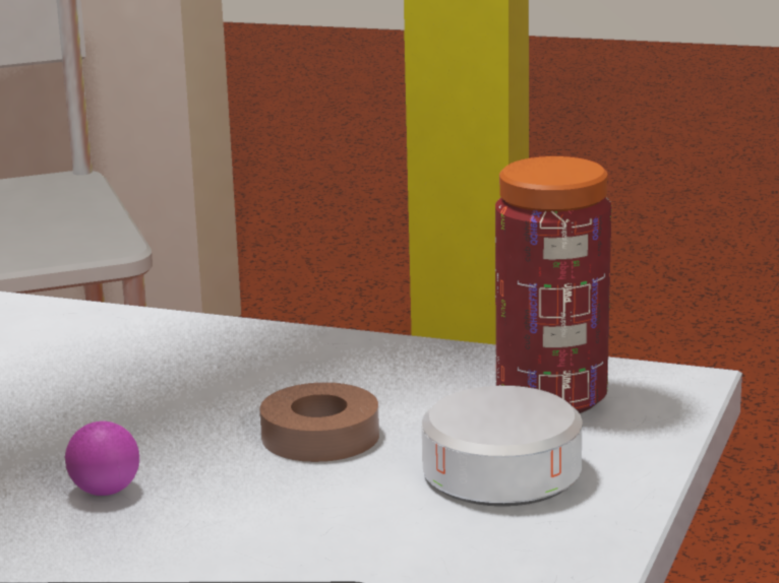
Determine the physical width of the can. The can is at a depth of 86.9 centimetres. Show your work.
Distance from the camera ~ 86.9 cm (as stated)
Opposite edges: (422, 446), (581, 446)
Size in pixels = 581 - 422 = 159 px
Focal length ~ 1840 px
True size = distance from the camera * size in pixels / focal length = 86.9 * 159 / 1840 = 7.5 cm
